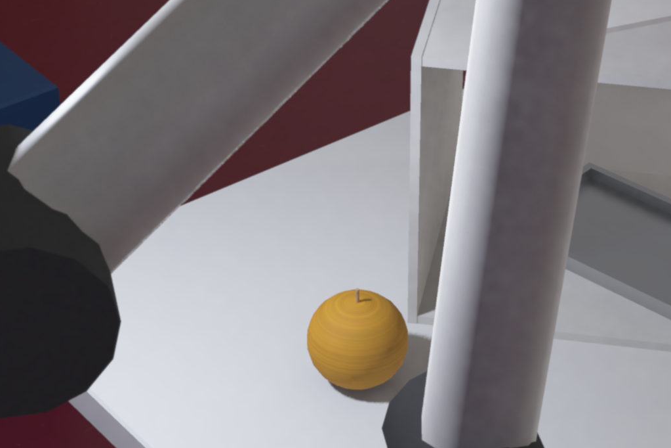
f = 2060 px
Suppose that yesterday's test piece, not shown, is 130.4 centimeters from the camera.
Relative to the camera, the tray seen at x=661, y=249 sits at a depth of 144.3 centimeters.
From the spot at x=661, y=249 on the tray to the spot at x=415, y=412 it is 40.5 centimeters.
